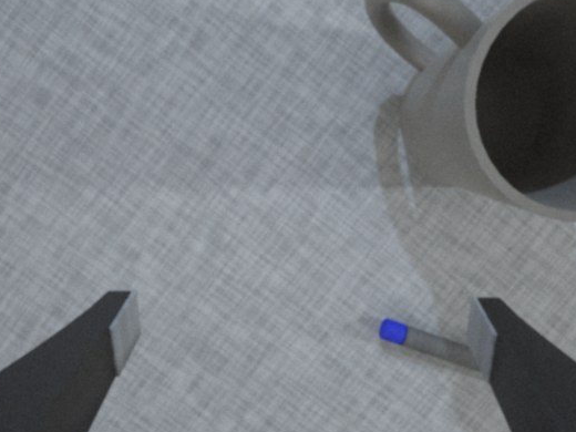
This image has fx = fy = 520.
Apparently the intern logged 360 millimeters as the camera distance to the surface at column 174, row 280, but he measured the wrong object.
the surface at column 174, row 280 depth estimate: 260 millimeters.
